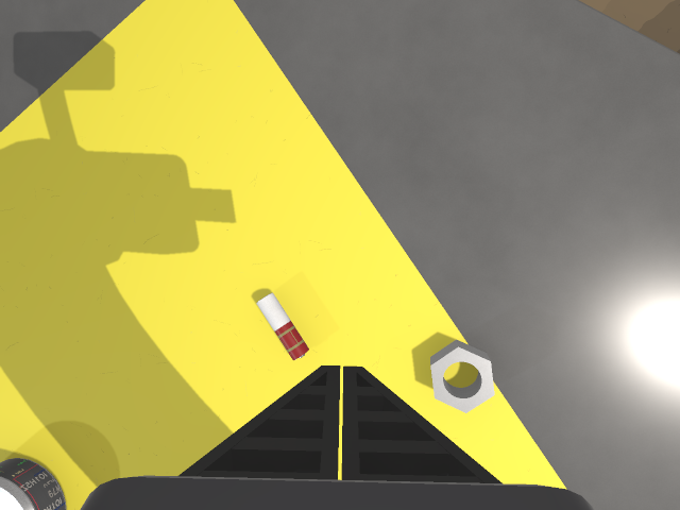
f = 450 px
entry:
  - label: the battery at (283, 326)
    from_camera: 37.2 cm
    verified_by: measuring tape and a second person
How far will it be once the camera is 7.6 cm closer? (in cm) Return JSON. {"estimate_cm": 29.6}
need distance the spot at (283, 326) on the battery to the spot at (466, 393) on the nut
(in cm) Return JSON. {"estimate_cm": 15.5}
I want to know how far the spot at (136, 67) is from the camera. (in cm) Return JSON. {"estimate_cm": 40}
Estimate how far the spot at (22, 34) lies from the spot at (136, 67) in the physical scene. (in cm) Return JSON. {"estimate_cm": 12.3}
